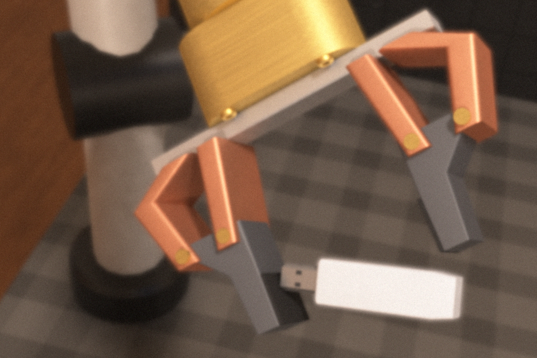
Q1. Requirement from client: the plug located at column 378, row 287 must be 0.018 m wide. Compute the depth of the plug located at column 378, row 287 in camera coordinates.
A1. around 0.243 m

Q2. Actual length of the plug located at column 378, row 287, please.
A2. around 0.053 m

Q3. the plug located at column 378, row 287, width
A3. around 0.013 m

